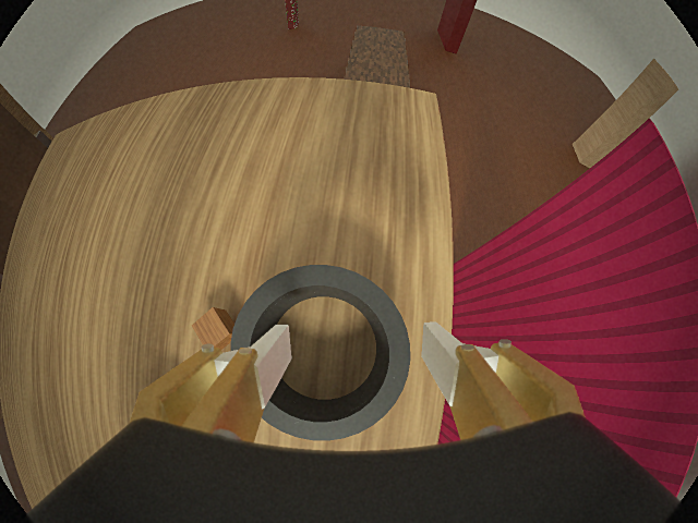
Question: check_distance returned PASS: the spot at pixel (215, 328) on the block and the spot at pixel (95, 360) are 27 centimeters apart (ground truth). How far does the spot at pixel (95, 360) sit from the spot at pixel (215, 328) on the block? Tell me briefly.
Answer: 27 centimeters, as you mentioned.

